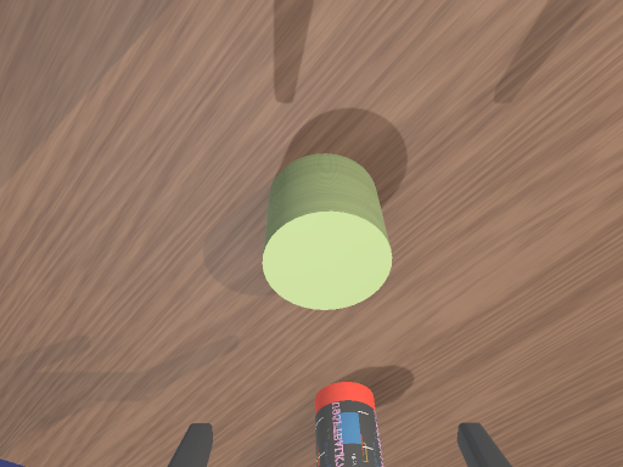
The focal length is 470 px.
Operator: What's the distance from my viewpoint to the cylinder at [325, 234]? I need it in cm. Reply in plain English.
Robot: It's about 19.4 cm away.
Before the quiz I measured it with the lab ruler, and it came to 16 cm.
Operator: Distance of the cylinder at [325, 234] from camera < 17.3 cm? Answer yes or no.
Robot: Yes.
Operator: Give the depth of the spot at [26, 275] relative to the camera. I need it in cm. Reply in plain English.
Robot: 22.3 cm.
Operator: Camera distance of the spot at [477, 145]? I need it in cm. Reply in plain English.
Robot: 18.6 cm from the camera.
